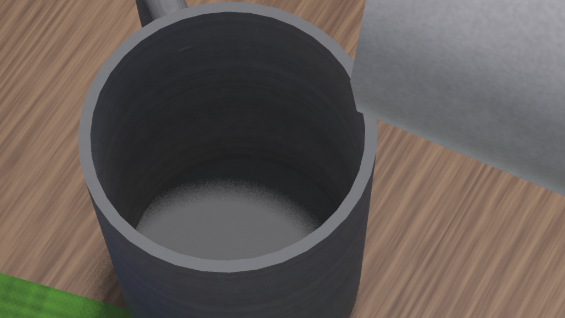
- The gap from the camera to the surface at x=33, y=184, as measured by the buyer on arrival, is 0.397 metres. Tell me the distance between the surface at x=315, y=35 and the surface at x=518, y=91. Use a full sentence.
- The Euclidean distance from the surface at x=315, y=35 to the surface at x=518, y=91 measures 0.166 metres.
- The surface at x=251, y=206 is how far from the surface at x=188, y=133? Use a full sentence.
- Measured in 3D, the distance from the surface at x=188, y=133 to the surface at x=251, y=206 is 0.03 metres.
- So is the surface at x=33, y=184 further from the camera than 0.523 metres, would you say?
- no
